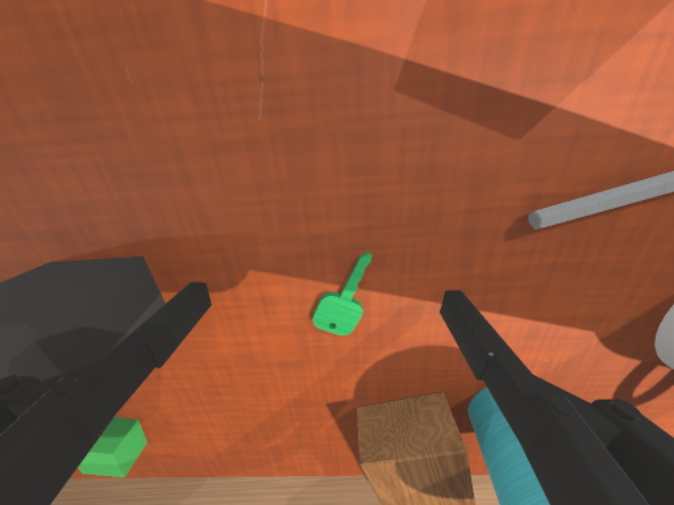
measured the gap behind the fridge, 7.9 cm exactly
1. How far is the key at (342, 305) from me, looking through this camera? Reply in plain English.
About 11.7 cm.
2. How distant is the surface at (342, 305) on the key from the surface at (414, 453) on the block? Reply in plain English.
Straight line: 9 cm.
